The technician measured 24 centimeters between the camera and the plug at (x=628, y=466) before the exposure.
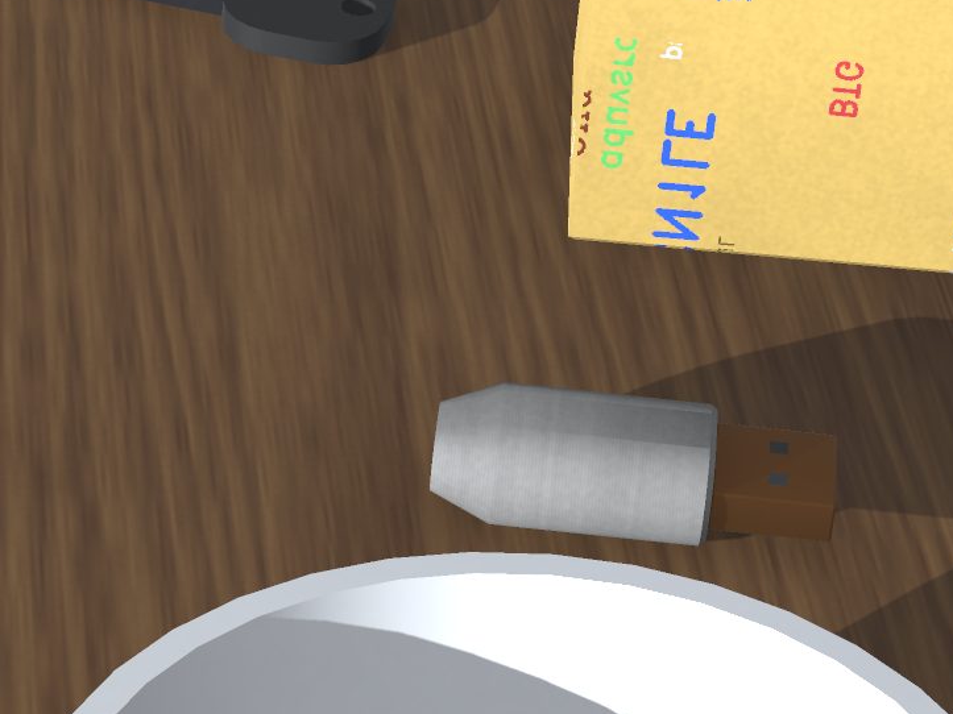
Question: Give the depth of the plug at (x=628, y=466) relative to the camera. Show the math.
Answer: Depth: about 24.0 cm (given)
There's nothing to calculate: the depth is 24.0 cm.
